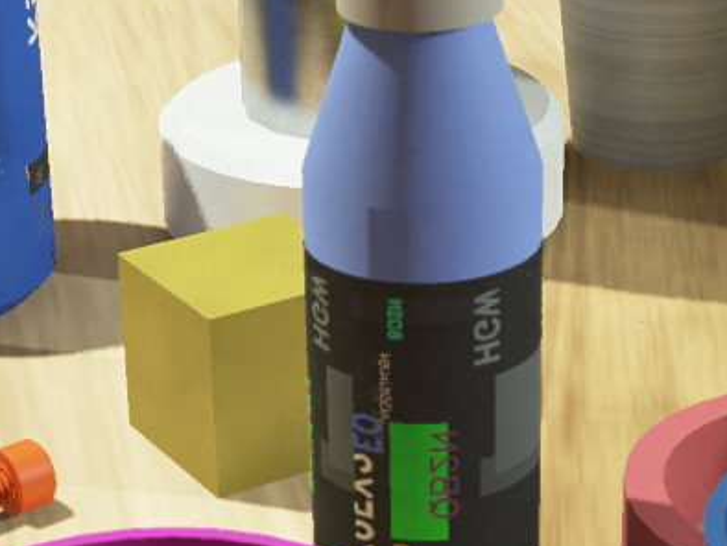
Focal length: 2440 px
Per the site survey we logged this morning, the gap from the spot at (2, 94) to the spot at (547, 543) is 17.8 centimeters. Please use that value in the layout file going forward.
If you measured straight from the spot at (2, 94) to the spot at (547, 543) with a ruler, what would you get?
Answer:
According to the information above, 17.8 centimeters.
